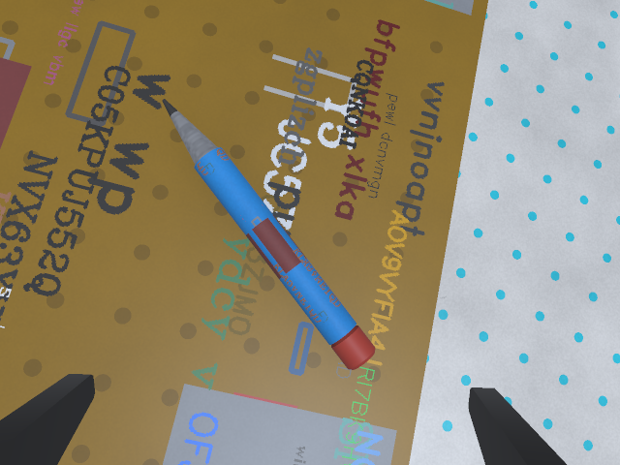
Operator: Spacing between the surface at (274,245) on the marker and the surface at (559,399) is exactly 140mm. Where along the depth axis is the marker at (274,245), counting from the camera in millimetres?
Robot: 207
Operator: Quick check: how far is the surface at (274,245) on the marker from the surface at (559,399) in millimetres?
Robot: 140
